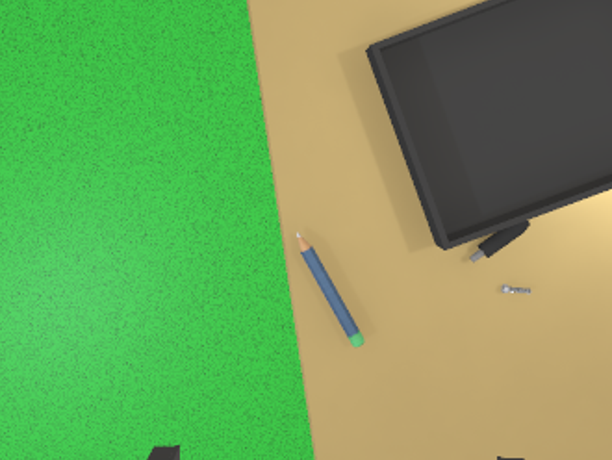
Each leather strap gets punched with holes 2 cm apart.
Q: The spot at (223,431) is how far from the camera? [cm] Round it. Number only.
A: 145
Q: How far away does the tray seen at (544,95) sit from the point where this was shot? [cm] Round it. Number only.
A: 44
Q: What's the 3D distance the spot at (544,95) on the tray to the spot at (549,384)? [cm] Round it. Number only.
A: 23
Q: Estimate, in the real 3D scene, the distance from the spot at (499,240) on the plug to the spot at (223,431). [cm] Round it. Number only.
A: 117
